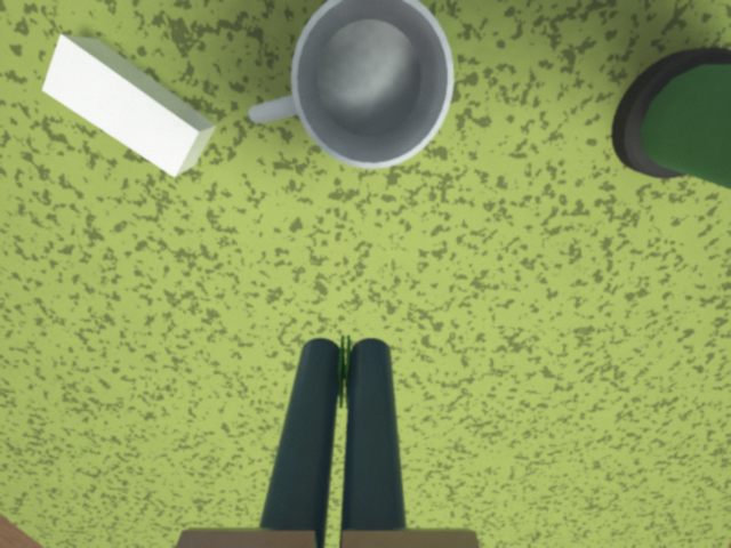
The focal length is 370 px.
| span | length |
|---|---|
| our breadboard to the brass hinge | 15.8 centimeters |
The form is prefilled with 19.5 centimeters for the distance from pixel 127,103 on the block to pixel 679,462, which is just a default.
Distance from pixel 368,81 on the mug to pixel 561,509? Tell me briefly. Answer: approx 63.4 centimeters
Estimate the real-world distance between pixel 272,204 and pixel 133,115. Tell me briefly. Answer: Somewhere around 11.4 centimeters.
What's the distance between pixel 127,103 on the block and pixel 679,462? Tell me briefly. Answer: My estimate is 73.4 centimeters.
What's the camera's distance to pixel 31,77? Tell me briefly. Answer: Depth: 27.3 centimeters.
